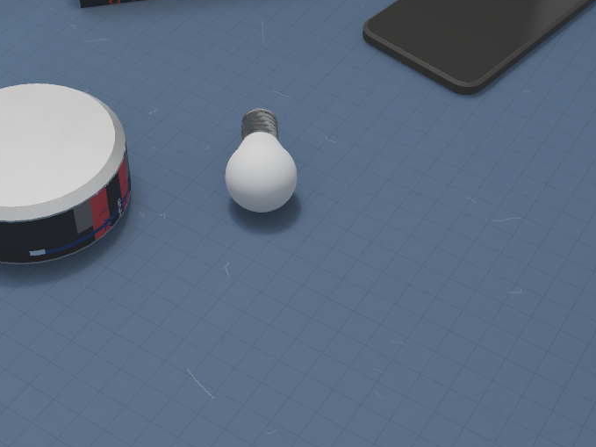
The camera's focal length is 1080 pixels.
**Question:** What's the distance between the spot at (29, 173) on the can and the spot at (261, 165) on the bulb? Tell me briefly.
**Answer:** roughly 9.7 centimetres

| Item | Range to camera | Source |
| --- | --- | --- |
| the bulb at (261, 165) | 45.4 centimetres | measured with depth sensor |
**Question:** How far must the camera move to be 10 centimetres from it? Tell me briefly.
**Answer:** It works out to 35.4 centimetres.

